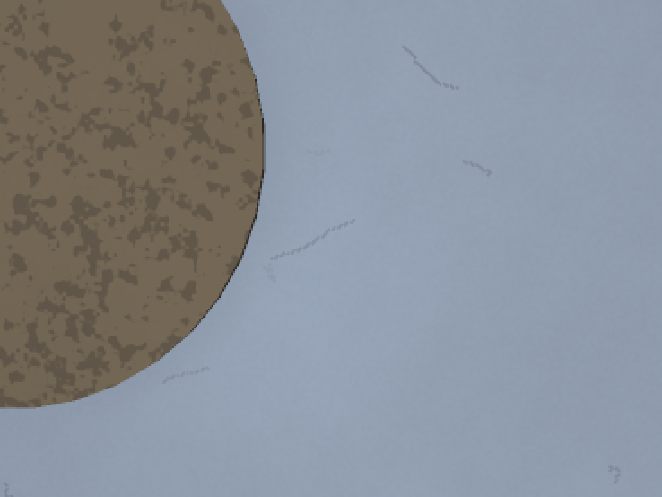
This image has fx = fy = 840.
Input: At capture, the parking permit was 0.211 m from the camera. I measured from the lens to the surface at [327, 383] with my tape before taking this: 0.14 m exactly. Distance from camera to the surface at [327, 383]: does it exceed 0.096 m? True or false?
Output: True
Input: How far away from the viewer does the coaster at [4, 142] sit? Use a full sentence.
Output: Along the camera's viewing axis, the coaster at [4, 142] is 0.136 m out.
